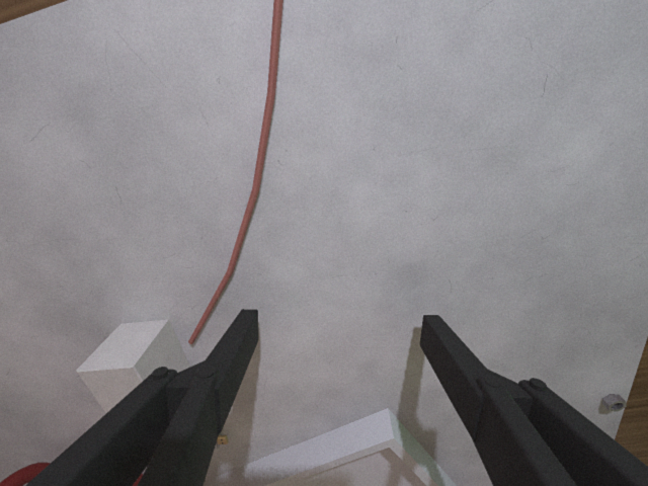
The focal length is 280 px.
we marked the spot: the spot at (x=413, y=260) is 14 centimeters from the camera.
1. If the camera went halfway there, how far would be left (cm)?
7 centimeters
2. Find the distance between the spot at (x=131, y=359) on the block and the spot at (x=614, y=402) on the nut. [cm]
27.6 centimeters
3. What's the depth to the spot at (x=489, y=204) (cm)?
12.7 centimeters
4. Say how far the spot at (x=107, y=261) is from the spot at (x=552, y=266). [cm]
22.1 centimeters
